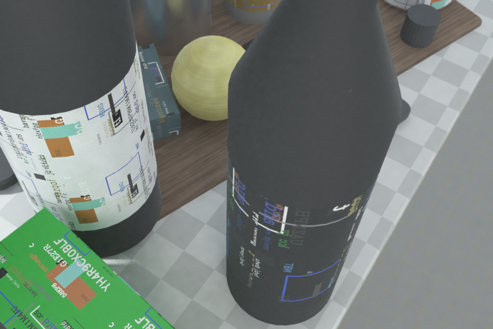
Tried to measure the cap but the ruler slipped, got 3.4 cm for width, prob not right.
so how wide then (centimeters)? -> I'd say 3 cm.
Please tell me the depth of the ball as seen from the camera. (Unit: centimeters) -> Depth: 42.8 cm.
